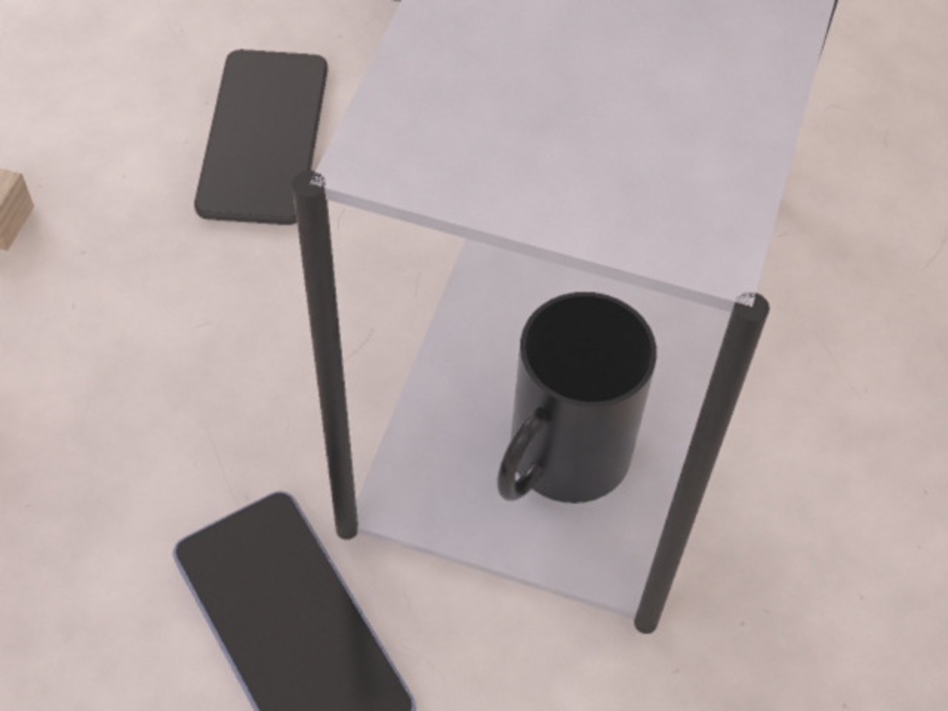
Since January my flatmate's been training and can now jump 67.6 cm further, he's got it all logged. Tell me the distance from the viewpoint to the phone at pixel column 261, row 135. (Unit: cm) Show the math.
True size ≈ 7.6 cm
Edges: (210, 125), (315, 148)
Size in the image = √((315 − 210)² + (148 − 125)²) = 107 px
Focal length ≈ 1430 px
Depth = focal length × true size / size in the image = 1430 × 7.6 / 107 = 101.6 cm
